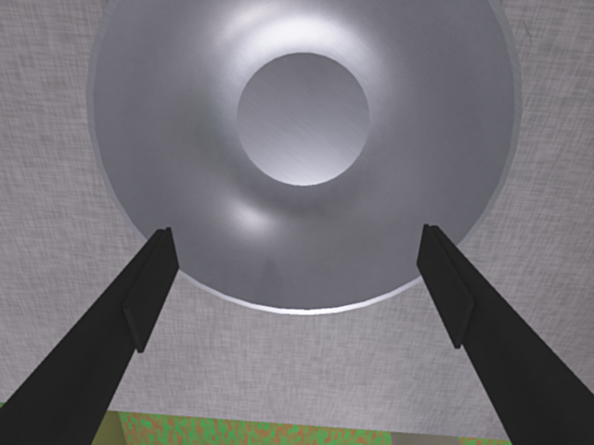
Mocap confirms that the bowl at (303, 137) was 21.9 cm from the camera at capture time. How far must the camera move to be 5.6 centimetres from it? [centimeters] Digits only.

16.3

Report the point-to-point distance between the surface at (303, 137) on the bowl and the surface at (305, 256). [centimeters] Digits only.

7.2

